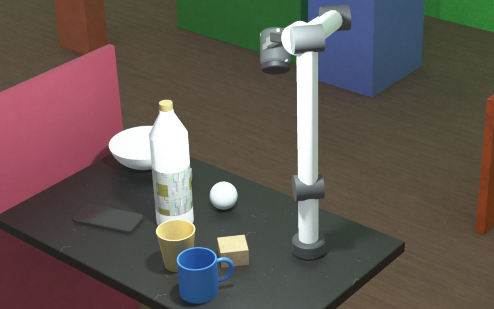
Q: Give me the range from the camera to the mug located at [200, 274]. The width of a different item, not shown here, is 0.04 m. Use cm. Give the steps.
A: Real span ~ 12.1 cm
Opposite edges: (178, 277), (232, 272)
Apparent span = sqrt((232 - 178)**2 + (277 - 272)**2) = 54 px
Focal length ~ 1050 px
Depth = focal length * real span / apparent span = 1050 * 12.1 / 54 = 235.3 cm
